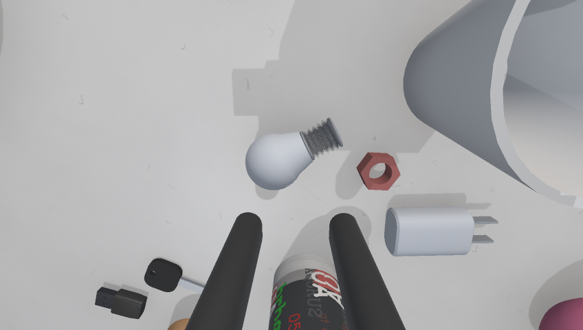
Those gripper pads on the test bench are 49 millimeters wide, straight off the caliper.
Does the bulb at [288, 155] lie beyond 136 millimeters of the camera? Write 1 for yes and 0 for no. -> 0
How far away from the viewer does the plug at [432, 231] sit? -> 137 millimeters
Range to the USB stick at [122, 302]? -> 166 millimeters
